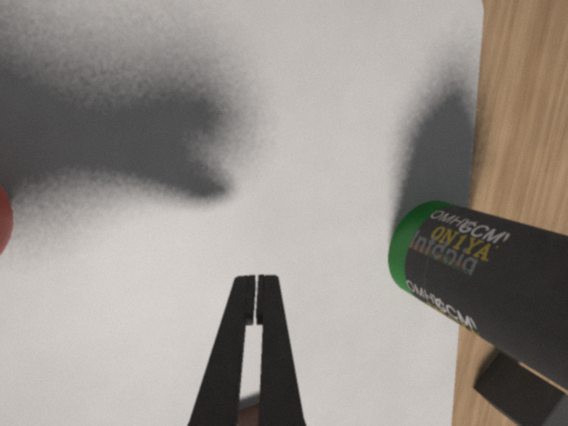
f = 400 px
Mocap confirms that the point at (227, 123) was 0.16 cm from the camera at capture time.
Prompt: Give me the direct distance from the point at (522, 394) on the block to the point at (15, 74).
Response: Roughly 33.6 cm.

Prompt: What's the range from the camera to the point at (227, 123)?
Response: It looks closer to 17.7 cm, so I'd double-check that 0.16 cm.

